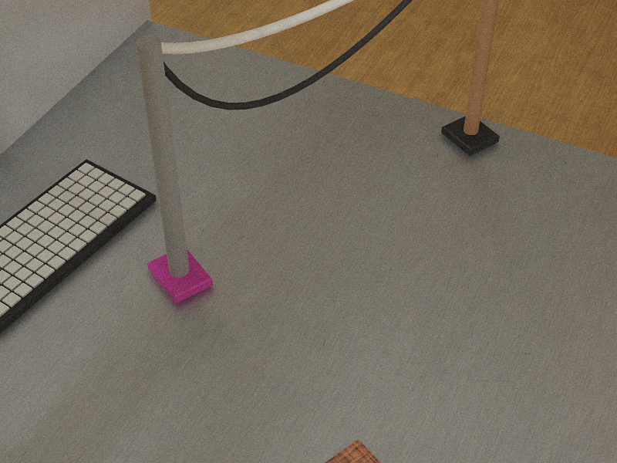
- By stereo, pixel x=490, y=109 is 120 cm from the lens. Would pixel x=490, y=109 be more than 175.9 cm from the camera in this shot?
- no
